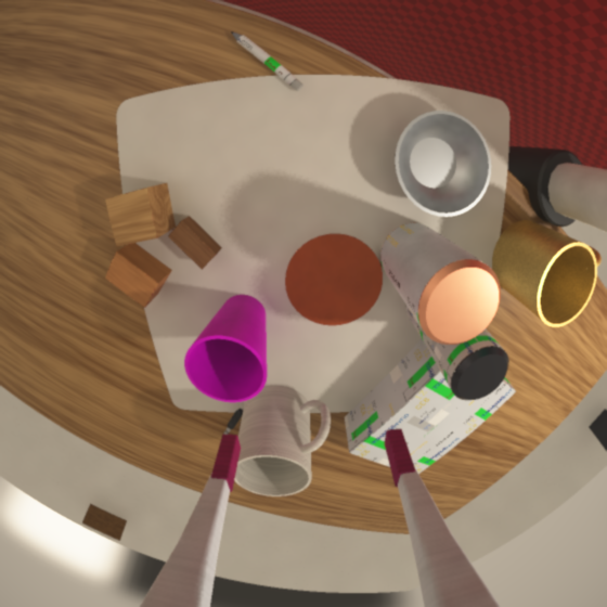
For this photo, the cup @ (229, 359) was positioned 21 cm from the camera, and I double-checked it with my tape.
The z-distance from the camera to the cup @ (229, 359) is 21 cm.
